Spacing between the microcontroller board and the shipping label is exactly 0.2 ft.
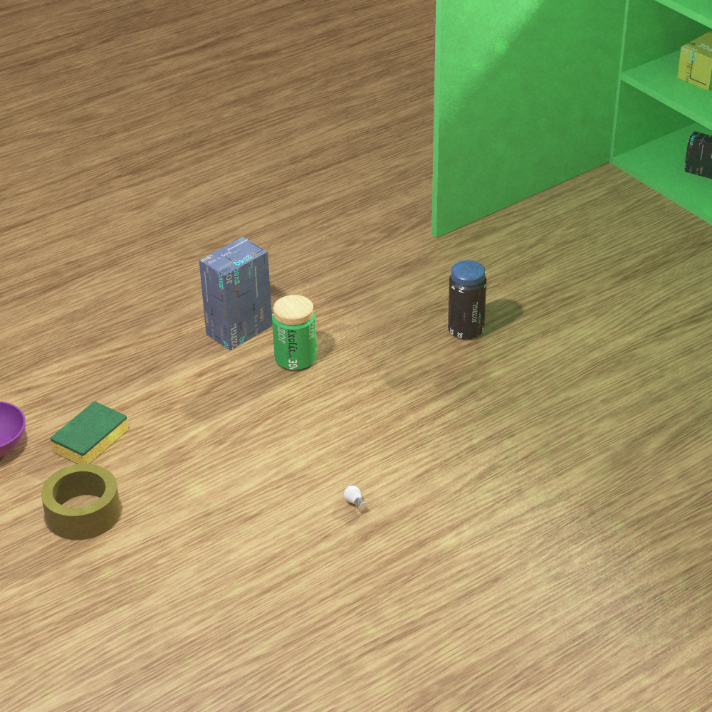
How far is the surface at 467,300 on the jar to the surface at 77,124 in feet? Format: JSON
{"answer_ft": 3.4}
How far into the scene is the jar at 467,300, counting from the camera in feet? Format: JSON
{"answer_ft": 8.1}
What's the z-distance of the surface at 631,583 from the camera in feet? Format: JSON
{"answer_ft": 6.9}
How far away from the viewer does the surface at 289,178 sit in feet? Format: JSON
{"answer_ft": 9.6}
